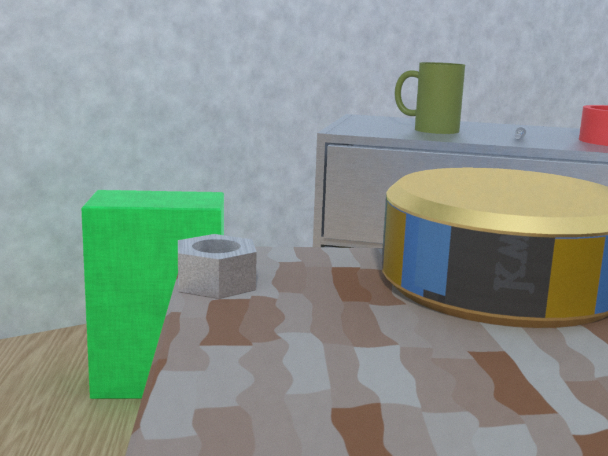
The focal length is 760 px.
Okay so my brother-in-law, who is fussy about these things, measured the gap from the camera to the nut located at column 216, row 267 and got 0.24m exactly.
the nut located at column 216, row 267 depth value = 0.24m
